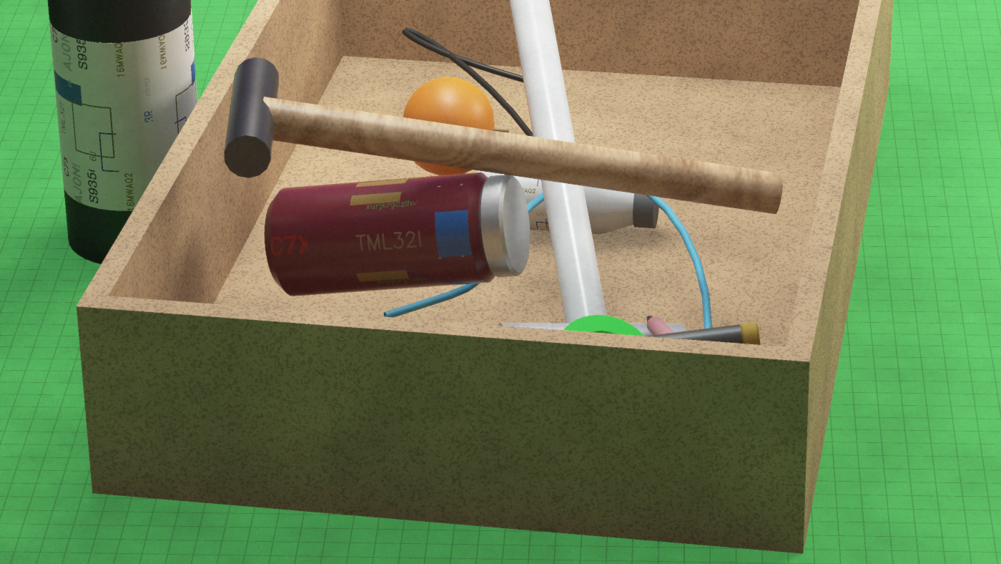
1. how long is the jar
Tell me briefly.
close to 0.16 meters
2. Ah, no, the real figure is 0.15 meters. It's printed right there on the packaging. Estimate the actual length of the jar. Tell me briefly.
It's 0.15 meters long.
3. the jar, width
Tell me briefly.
0.06 meters
